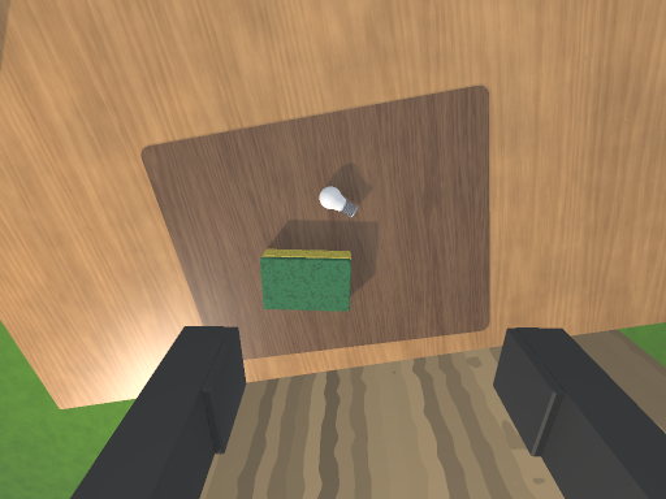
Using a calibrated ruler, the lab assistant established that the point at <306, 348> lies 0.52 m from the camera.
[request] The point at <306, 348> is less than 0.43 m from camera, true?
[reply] no
